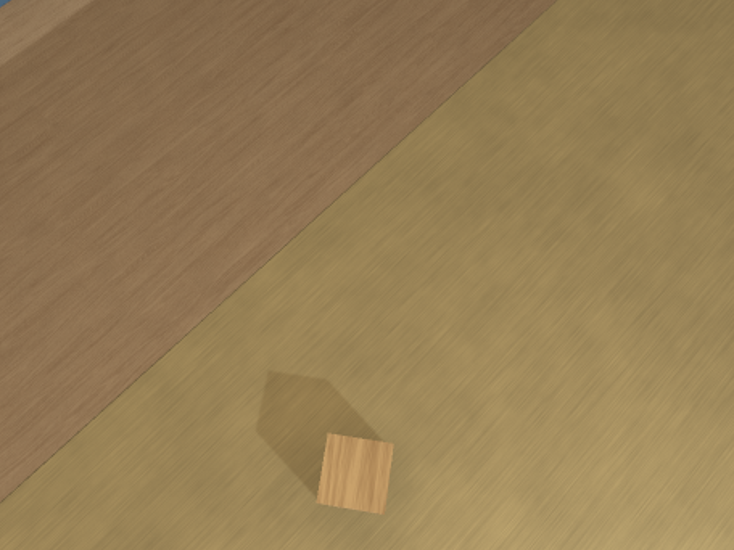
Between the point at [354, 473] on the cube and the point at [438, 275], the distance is 6.9 inches.
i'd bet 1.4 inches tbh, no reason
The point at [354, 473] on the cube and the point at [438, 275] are 6.9 inches apart.
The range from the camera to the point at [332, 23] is 59.1 inches.
